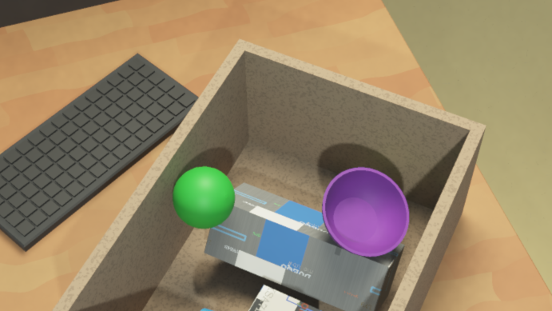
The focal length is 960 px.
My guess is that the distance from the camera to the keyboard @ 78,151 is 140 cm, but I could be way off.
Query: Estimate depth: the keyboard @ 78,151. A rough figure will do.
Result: 121 cm
